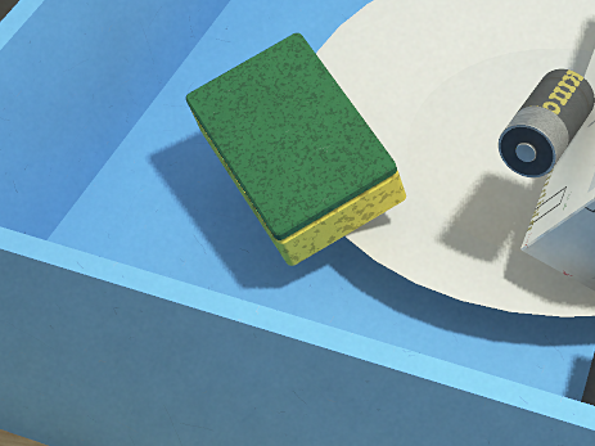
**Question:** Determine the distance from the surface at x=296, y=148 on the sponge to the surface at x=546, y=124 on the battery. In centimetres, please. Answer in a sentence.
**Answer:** The distance is about 12 cm.

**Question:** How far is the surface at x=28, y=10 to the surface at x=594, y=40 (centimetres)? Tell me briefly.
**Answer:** ~30.1 cm

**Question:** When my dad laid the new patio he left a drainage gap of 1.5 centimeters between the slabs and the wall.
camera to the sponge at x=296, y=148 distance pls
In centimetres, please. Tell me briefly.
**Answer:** 80.1 cm.

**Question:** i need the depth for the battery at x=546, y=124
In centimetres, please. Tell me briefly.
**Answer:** Depth: 74 cm.

